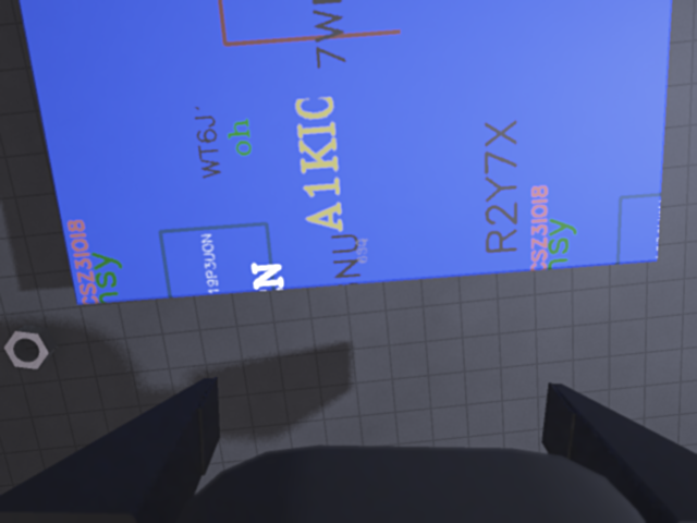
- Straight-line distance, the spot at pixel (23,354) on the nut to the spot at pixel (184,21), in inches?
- Estimated: 5 in.
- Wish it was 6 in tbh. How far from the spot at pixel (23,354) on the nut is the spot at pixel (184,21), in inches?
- Somewhere around 5 in.
